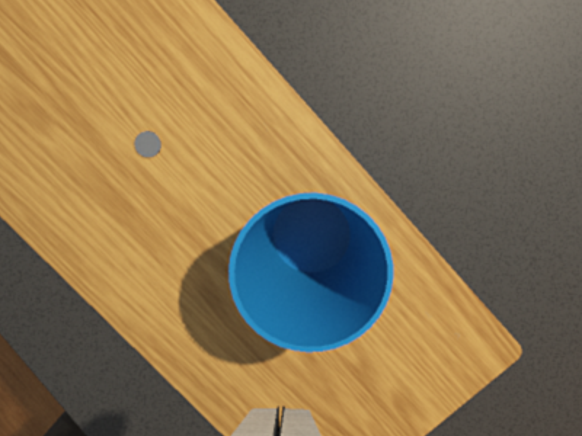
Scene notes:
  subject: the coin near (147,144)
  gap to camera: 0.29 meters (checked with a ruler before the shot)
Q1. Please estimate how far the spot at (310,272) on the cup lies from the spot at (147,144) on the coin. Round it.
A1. 0.11 meters

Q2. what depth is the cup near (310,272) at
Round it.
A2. 0.3 meters

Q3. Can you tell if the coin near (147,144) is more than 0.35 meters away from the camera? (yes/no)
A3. no

